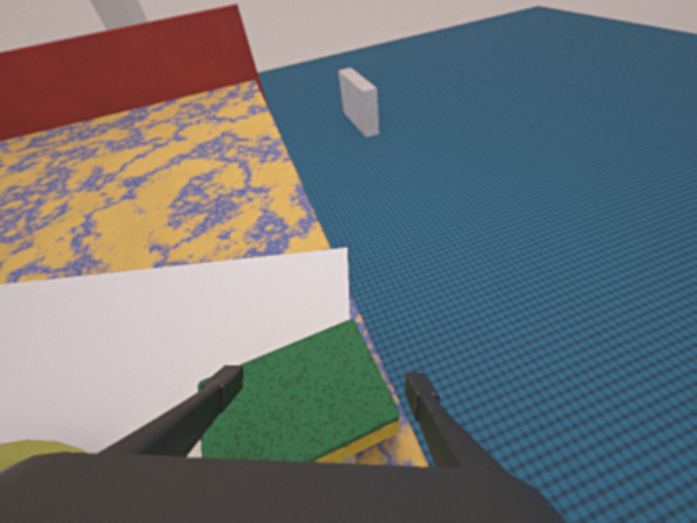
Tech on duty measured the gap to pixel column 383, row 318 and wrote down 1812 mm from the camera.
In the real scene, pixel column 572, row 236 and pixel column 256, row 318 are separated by 2316 mm, point to point.
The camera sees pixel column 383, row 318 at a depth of 1812 mm.
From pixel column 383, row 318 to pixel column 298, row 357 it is 1573 mm.
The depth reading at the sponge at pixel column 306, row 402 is 249 mm.
